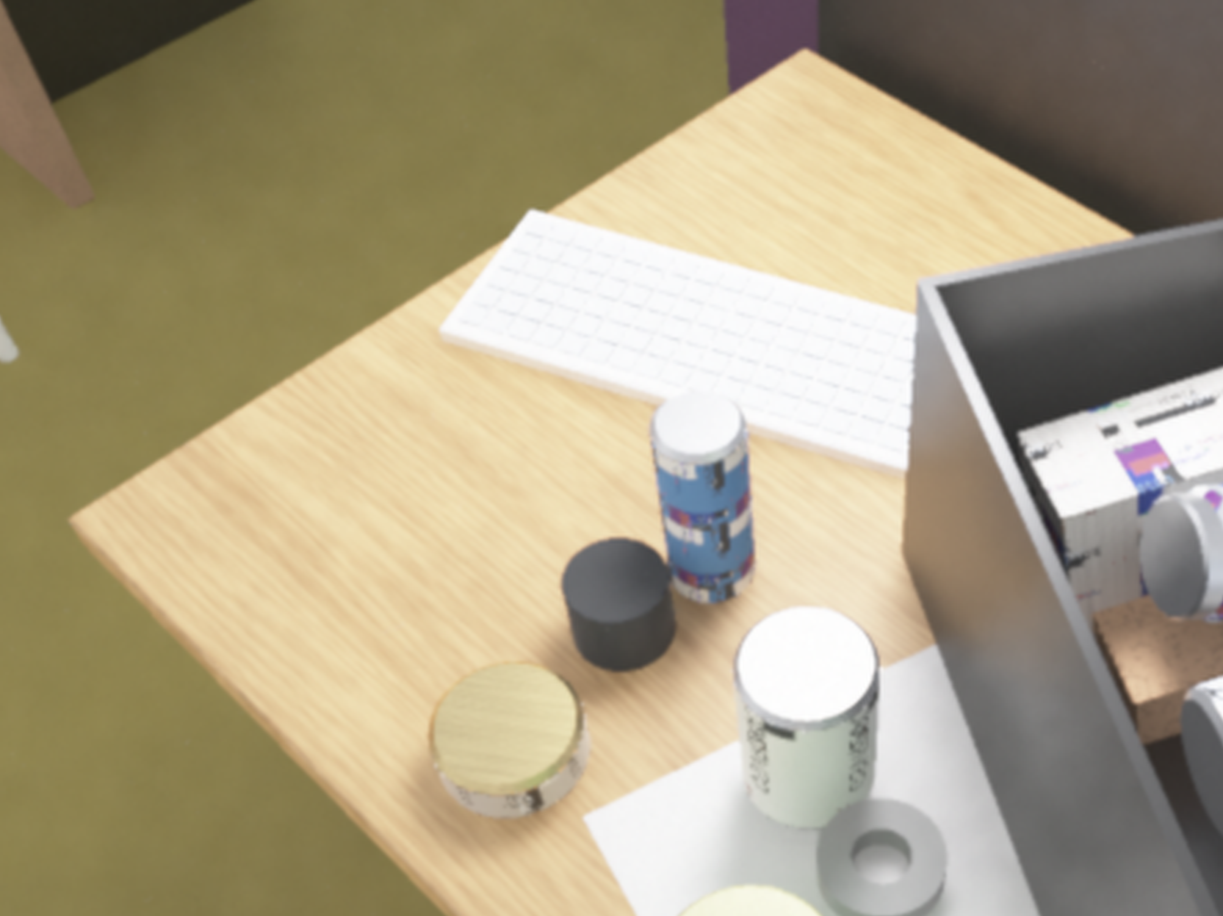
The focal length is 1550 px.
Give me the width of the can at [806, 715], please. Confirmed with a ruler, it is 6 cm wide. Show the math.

Real span ~ 6.0 cm (as stated)
No estimate is needed, so the answer is 6.0 cm.
